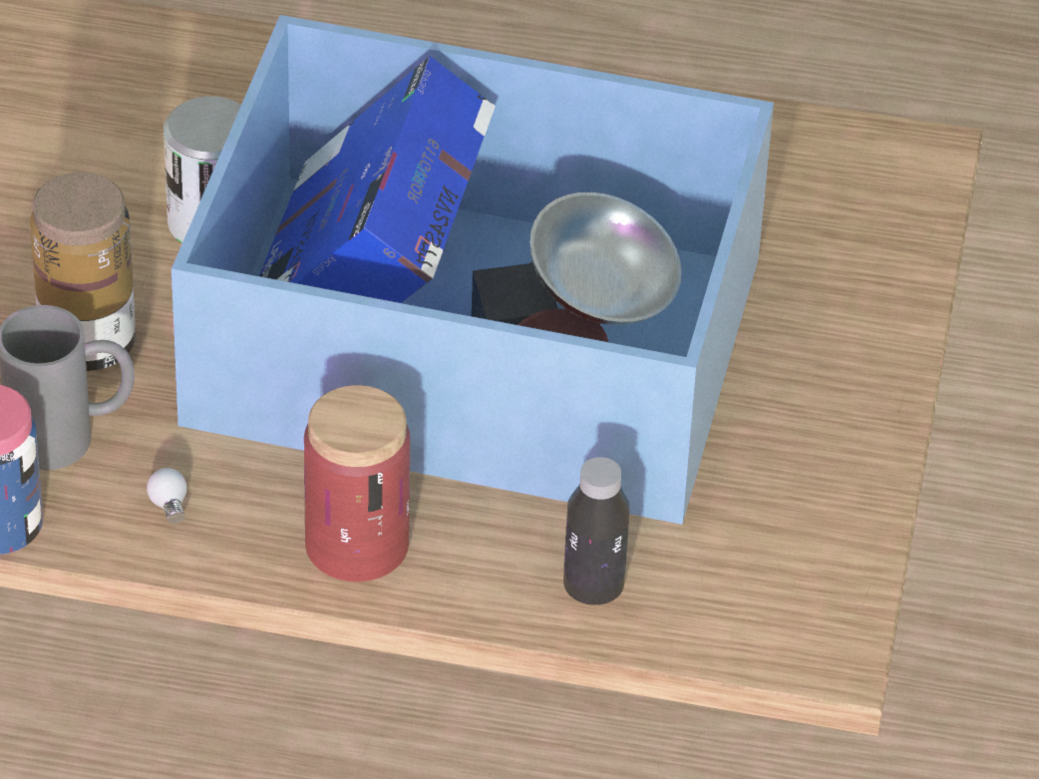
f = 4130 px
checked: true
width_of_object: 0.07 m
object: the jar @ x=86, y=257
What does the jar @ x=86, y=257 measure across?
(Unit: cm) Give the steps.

Physical span = 7.0 cm (given)
Answer: 7.0 cm
